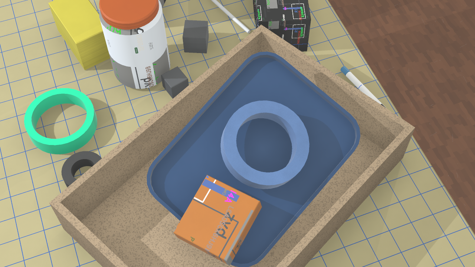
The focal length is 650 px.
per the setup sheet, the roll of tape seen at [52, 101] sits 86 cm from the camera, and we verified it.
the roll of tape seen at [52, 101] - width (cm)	8.7
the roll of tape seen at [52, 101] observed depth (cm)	86
